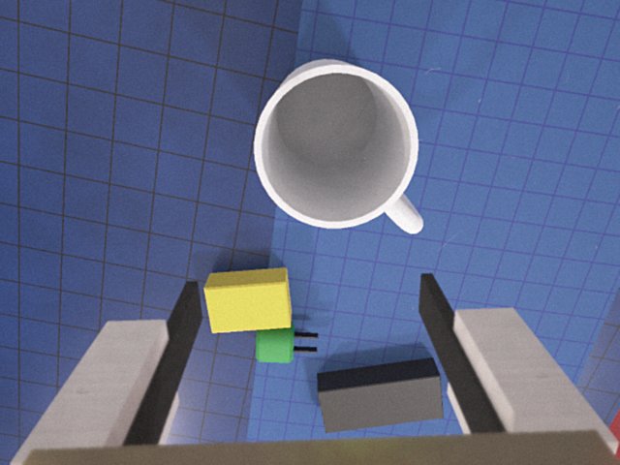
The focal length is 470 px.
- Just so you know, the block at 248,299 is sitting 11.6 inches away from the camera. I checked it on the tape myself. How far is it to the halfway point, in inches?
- 5.8 inches.
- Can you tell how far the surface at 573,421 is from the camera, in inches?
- About 2.8 inches.
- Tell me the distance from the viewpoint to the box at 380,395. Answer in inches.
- About 12.7 inches.
